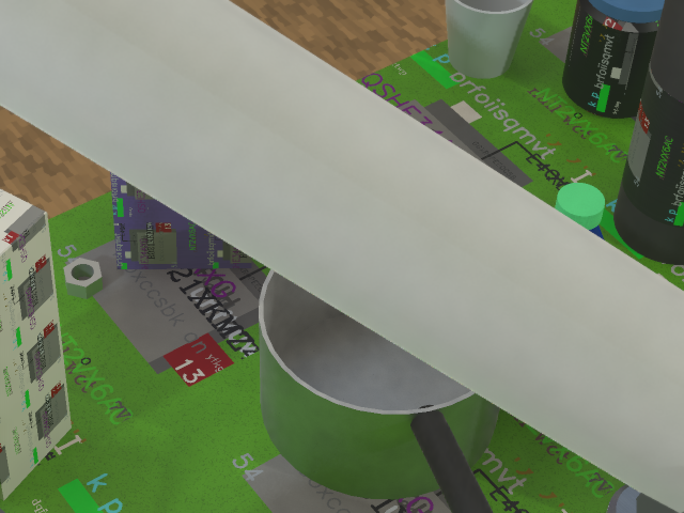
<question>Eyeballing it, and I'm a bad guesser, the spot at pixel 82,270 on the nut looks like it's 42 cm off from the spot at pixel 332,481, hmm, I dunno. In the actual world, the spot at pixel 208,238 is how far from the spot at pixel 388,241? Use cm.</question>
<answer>About 69.8 cm</answer>
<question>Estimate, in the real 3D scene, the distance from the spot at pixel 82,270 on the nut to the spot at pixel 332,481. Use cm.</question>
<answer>About 26 cm</answer>
